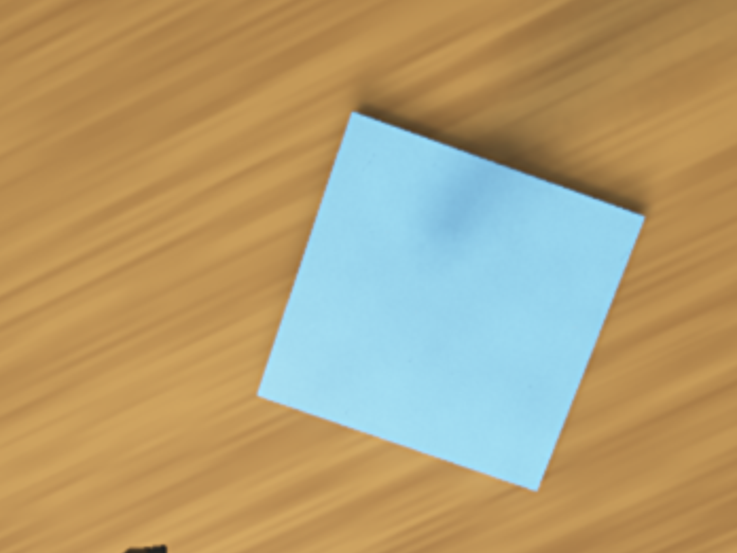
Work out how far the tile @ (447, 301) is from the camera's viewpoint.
About 0.22 m

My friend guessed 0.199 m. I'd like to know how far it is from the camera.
About 0.22 m

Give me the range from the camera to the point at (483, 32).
About 0.21 m

